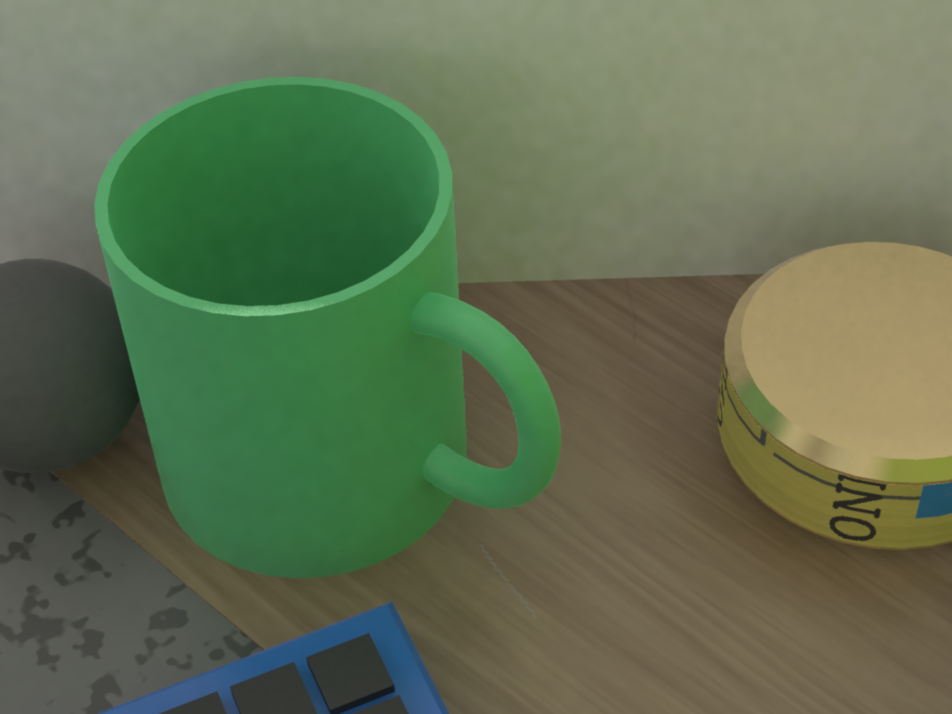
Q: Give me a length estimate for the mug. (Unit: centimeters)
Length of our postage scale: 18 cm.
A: 12.6
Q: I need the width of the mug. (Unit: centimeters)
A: 8.4
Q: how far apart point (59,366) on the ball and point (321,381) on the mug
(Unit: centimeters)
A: 8.1
